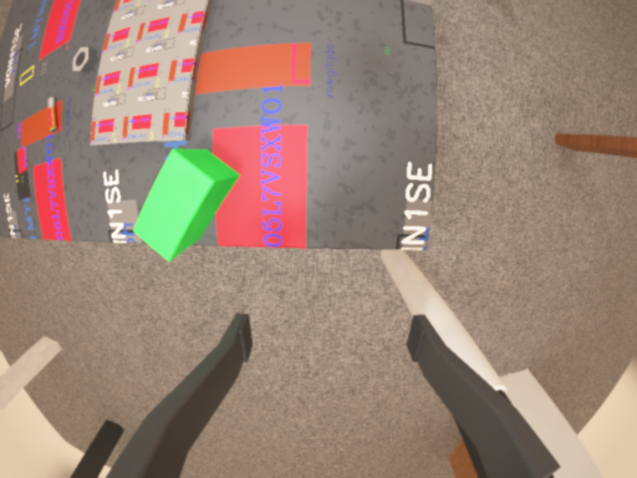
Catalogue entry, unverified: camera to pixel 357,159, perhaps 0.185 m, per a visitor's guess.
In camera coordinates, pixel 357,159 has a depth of 0.239 m.
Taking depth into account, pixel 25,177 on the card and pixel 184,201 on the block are 0.389 m apart.
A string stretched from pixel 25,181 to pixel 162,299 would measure 0.998 m.
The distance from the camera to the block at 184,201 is 0.185 m.
